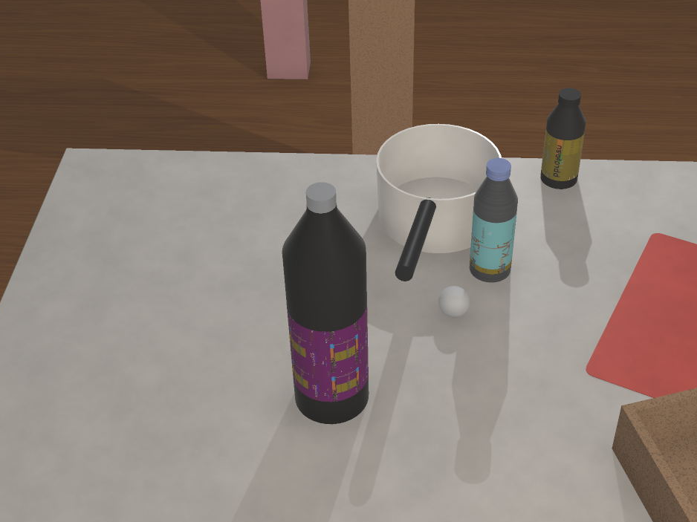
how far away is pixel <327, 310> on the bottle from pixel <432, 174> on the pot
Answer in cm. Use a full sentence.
The distance from pixel <432, 174> on the pot to pixel <327, 310> on the bottle is 50.7 cm.

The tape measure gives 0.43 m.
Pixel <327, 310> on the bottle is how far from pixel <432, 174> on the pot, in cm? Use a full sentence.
Taking depth into account, pixel <432, 174> on the pot and pixel <327, 310> on the bottle are 43 cm apart.

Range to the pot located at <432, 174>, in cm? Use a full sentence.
Relative to the camera, the pot located at <432, 174> sits at a depth of 135.1 cm.

